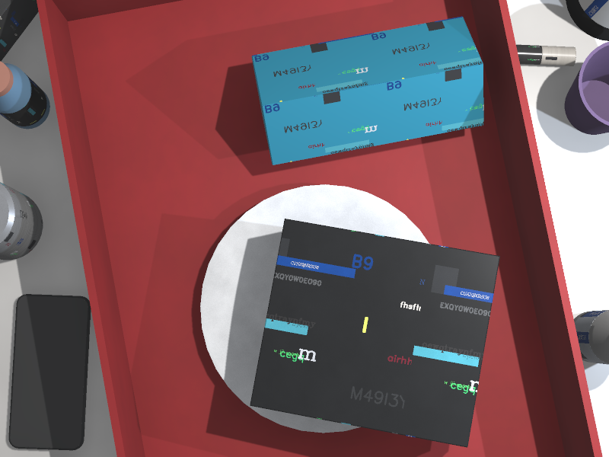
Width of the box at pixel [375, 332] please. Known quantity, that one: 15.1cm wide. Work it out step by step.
Physical size = 15.1 cm (your figure)
So the width is 15.1 cm.
